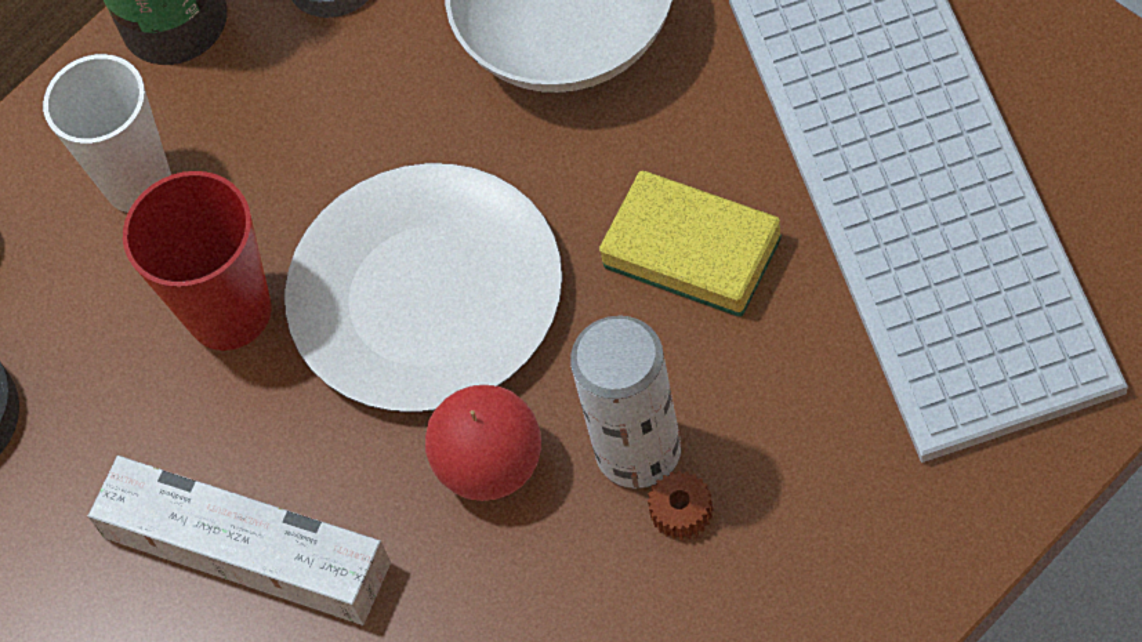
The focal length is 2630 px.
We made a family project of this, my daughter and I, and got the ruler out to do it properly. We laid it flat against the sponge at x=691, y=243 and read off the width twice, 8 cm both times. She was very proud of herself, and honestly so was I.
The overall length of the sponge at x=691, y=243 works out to 12 cm.
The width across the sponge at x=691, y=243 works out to 8 cm.
